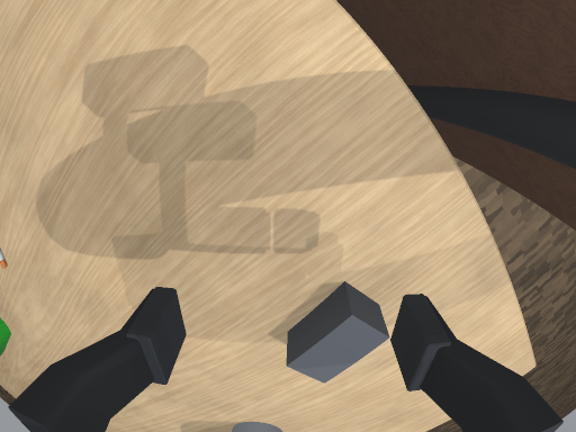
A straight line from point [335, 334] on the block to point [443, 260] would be 89mm long.
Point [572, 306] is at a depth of 1059mm.
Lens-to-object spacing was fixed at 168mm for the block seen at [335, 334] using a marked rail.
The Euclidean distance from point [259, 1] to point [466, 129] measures 584mm.
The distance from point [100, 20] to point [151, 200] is 118mm.
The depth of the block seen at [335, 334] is 168mm.
